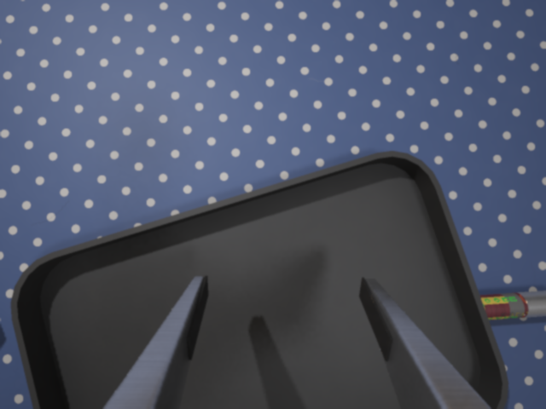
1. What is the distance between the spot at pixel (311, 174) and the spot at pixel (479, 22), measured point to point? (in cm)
15.9 centimetres
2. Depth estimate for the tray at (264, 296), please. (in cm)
The depth is 19.6 centimetres.
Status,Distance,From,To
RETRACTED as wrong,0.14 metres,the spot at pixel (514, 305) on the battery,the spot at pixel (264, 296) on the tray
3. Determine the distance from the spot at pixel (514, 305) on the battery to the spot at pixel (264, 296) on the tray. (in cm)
approx 14.4 centimetres
